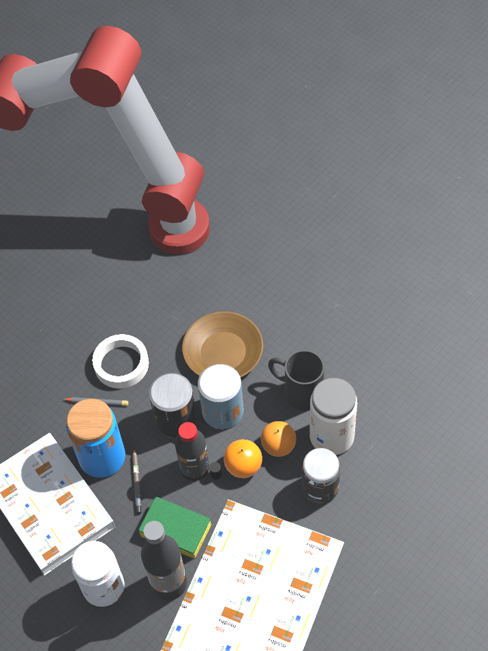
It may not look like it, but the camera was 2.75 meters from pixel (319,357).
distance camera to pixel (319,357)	2.75 meters
